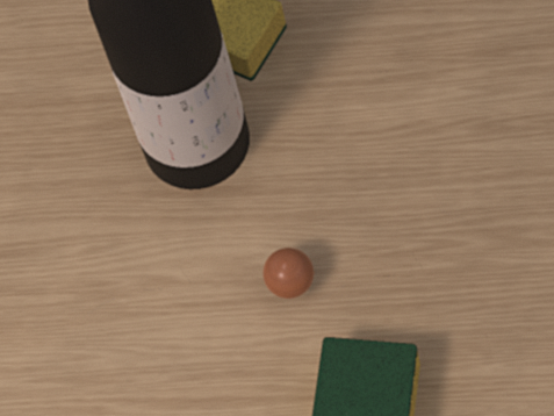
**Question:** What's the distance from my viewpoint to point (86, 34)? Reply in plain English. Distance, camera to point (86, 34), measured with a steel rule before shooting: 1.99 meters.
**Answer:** That's 1.99 meters.

